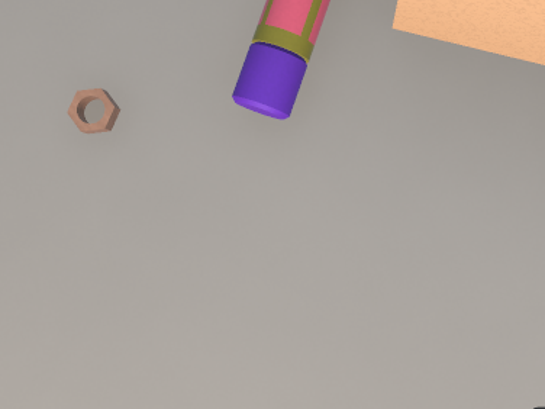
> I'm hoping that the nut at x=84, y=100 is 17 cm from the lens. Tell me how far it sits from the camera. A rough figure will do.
~19 cm.
